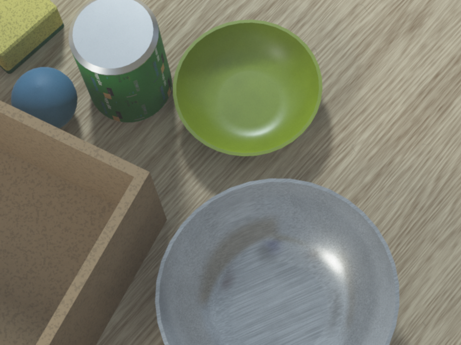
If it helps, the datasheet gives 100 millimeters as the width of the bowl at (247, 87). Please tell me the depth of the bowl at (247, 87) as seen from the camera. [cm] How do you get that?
Physical span ~ 10.0 cm (given)
Opposite edges: (173, 87), (322, 87)
Apparent span = 322 - 173 = 149 px
Focal length ~ 1250 px
Depth = focal length * physical span / apparent span = 1250 * 10.0 / 149 = 83.9 cm
